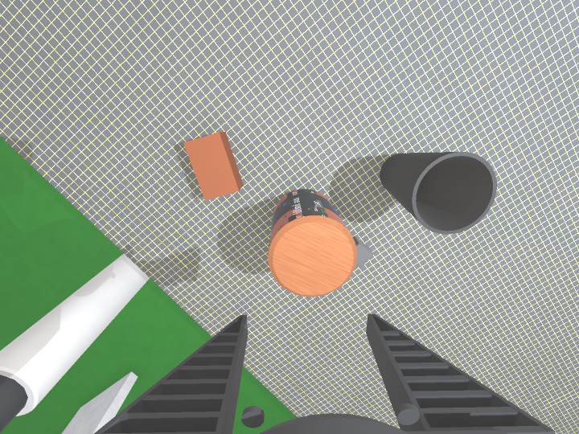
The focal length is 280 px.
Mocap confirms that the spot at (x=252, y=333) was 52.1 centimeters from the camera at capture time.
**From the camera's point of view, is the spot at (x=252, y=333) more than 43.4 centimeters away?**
Yes

